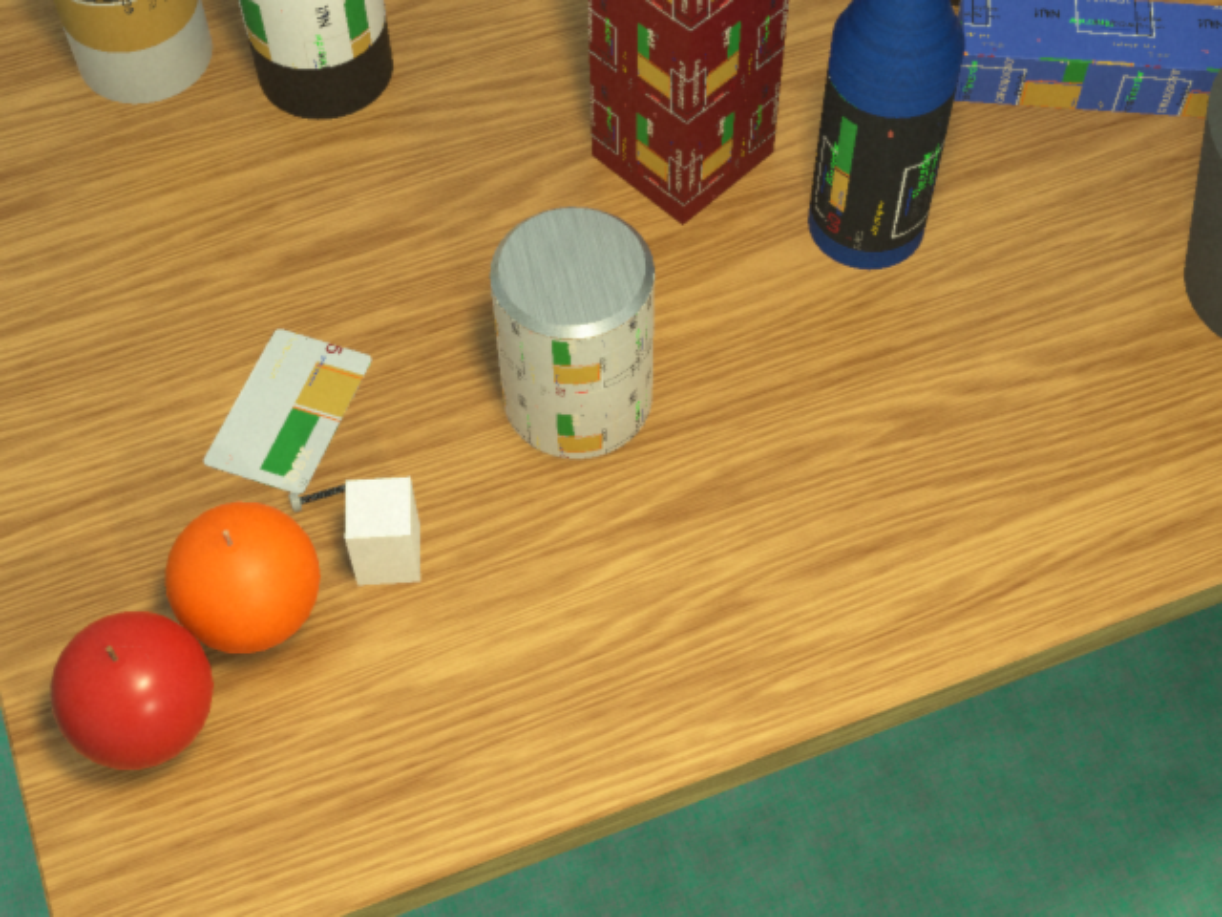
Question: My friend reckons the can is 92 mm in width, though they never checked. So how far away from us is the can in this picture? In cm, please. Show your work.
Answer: Physical span ≈ 7.0 cm
Edge pixels: (497, 332), (652, 332)
Span in the image = 652 - 497 = 155 px
Focal length ≈ 1820 px
Depth = focal length · physical span / span in the image = 1820 · 7.0 / 155 = 82.2 cm
